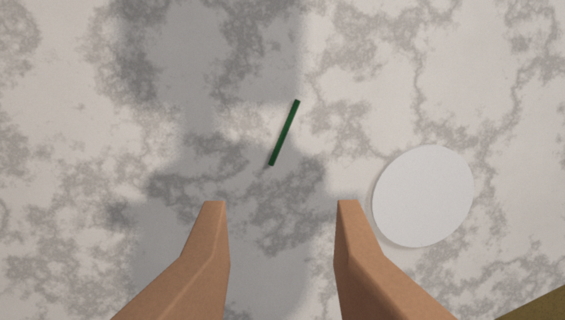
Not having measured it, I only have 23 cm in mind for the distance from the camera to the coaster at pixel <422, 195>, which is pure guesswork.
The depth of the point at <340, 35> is 27.8 cm.
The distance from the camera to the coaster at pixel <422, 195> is 31.9 cm.
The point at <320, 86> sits 28.6 cm from the camera.
